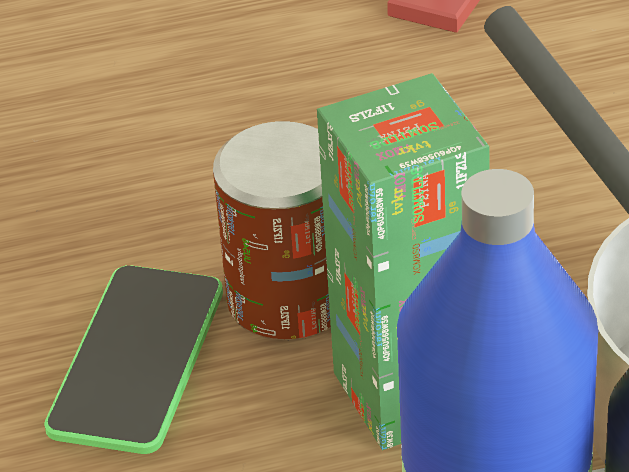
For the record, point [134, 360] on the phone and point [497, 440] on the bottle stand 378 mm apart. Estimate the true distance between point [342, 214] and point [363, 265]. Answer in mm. 30 mm
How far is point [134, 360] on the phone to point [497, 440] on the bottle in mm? 378 mm
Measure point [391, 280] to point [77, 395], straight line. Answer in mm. 218 mm
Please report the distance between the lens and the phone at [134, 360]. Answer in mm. 1323 mm
